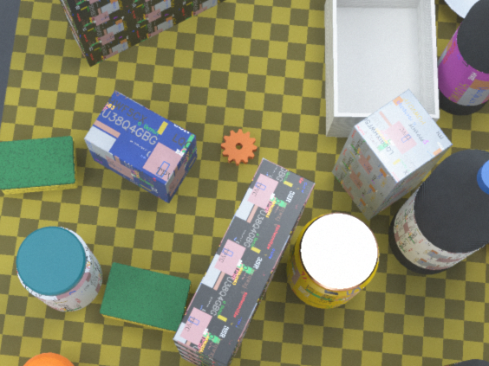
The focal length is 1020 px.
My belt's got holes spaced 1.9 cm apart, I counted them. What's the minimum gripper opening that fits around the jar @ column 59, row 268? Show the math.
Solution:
Distance from the camera ≈ 103.6 cm
Edges: (33, 294), (84, 243)
Size in the image = √((84 - 33)² + (294 - 243)²) = 72 px
Physical size = distance from the camera · size in the image / focal length = 103.6 · 72 / 1020 = 7.3 cm
